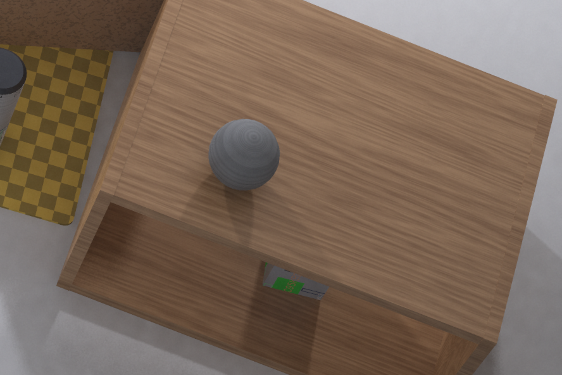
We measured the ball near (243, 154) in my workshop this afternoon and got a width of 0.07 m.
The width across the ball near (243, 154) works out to 0.07 m.
